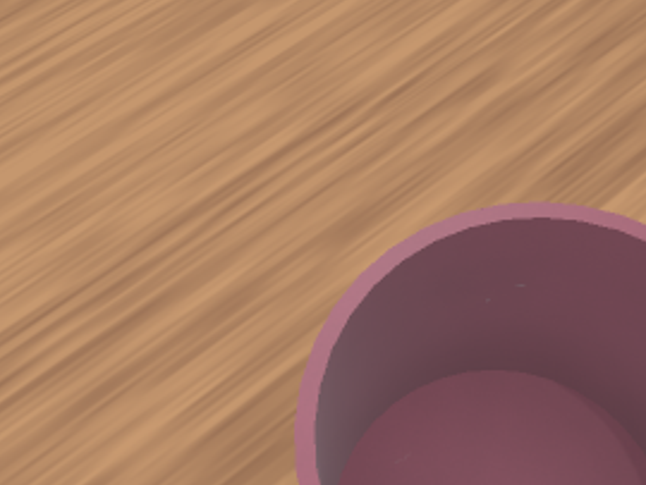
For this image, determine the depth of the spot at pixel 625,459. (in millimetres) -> 222
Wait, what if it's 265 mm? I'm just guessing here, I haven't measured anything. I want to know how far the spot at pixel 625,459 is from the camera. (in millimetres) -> 222
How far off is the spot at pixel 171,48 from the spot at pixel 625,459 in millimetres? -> 159
